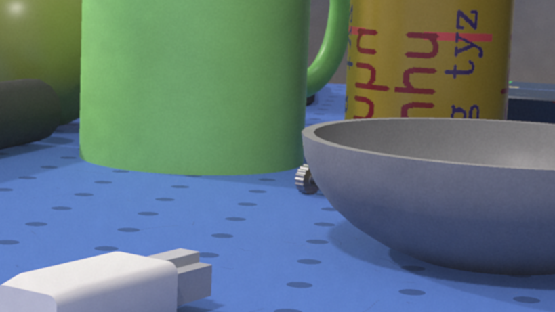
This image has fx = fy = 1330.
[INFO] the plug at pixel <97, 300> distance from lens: 240 mm.
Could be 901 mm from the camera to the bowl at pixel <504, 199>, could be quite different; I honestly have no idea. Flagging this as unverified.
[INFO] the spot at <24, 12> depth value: 530 mm.
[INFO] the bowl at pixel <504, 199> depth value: 291 mm.
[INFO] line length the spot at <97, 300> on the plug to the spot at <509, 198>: 99 mm.
